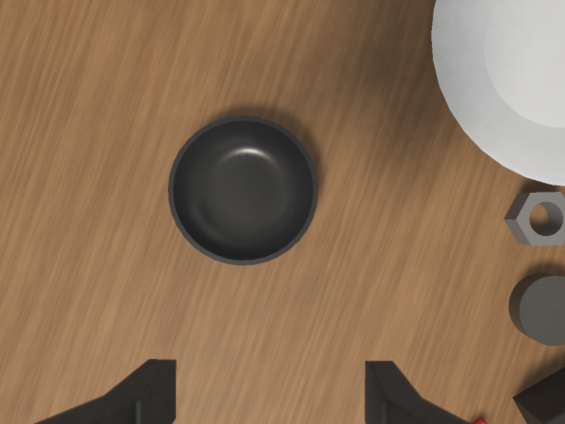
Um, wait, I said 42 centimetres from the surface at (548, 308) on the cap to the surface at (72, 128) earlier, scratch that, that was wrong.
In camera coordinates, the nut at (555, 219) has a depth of 28.8 centimetres.
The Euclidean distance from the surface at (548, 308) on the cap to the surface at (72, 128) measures 31.2 centimetres.
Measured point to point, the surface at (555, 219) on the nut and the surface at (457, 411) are 13.5 centimetres apart.
